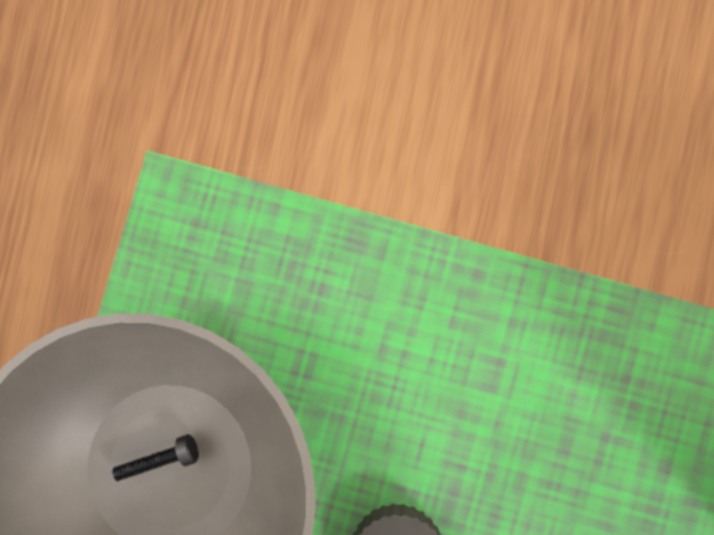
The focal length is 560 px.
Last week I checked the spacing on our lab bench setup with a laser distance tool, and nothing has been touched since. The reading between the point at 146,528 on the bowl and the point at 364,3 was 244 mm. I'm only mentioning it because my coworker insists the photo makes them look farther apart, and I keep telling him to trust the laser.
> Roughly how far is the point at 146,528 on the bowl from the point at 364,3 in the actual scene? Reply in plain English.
According to the information above, 244 mm.
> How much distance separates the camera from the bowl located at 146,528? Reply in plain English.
230 mm from the camera.
